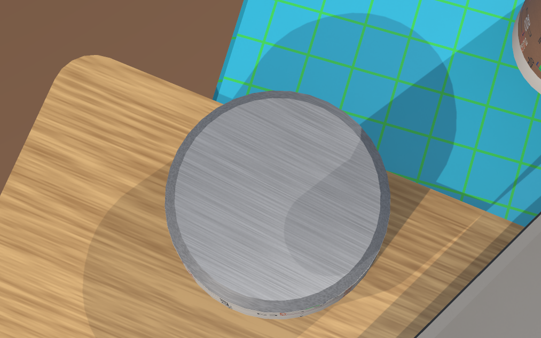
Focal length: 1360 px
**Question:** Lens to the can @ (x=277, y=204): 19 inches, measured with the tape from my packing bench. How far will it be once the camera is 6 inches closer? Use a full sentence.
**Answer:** Going by the figure you gave, it's 13 inches.

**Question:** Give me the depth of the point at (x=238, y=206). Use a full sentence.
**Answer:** The camera depth at the point at (x=238, y=206) is 19 inches.

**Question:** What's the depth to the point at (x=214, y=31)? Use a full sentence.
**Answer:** In camera coordinates, the point at (x=214, y=31) has a depth of 52 inches.

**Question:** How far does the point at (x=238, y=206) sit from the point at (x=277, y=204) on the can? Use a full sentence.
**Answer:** Taking depth into account, the point at (x=277, y=204) on the can and the point at (x=238, y=206) are 0.5 inches apart.

